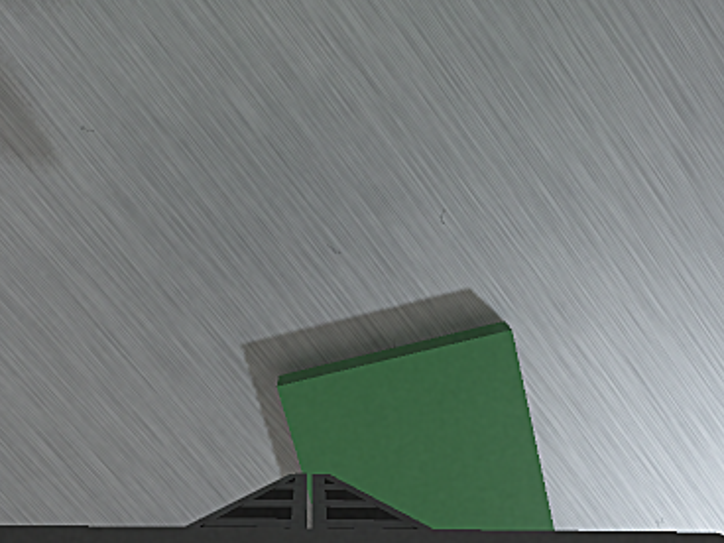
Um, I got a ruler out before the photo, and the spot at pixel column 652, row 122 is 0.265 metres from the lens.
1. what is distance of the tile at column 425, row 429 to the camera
0.276 metres
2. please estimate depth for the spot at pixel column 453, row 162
0.265 metres
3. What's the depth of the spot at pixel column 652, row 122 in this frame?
0.265 metres
